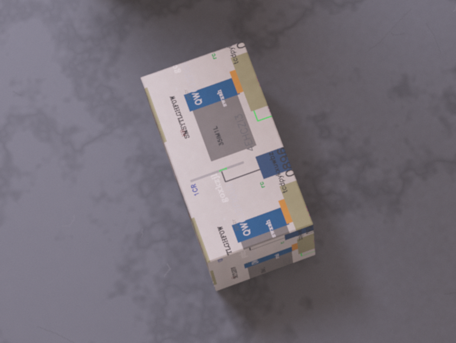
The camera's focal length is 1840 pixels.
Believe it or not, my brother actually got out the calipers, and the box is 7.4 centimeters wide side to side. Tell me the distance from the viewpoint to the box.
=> Approx. 122.6 centimeters
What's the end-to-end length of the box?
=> Approx. 15.6 centimeters
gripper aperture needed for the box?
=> 7.4 centimeters
